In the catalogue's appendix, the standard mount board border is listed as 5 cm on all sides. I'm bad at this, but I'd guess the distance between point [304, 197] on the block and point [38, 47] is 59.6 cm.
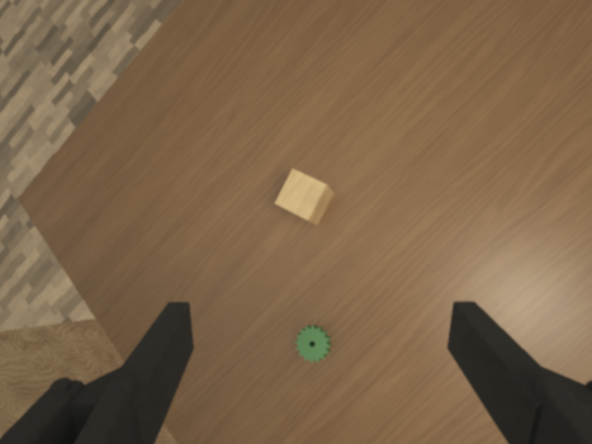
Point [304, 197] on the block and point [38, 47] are 201.2 cm apart.
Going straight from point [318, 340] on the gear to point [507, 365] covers 27.1 cm.
